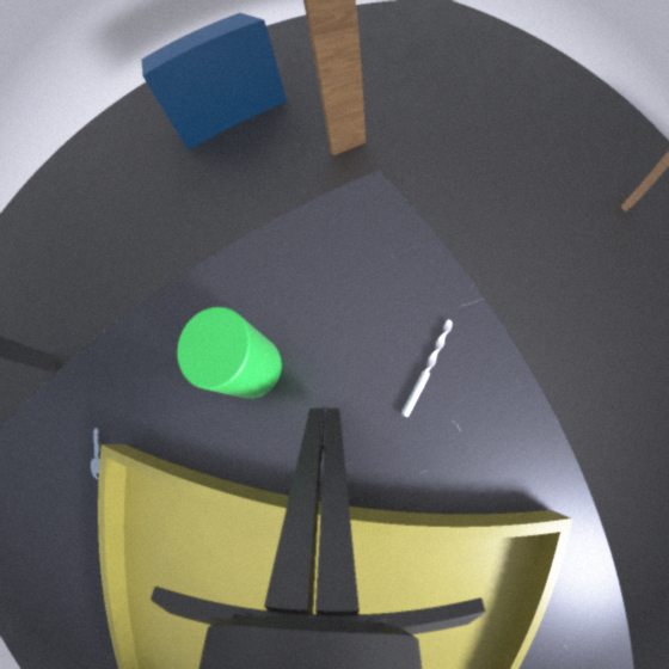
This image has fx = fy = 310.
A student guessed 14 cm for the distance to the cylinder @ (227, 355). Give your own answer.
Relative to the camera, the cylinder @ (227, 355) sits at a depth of 13.7 cm.
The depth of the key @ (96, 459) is 18 cm.
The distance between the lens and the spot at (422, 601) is 13.4 cm.
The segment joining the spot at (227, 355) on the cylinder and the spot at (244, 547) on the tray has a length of 12.7 cm.
